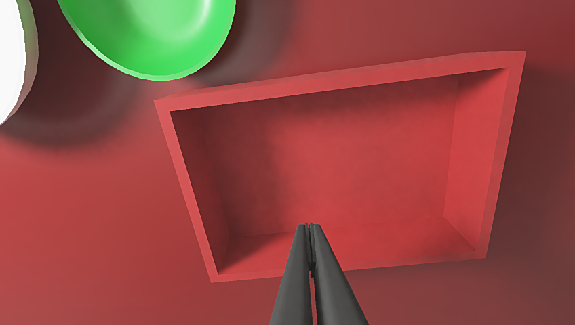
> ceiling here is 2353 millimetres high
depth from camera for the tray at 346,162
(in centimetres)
20.7
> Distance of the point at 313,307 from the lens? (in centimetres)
27.2
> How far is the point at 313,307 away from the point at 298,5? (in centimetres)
27.5
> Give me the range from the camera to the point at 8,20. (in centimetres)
17.1
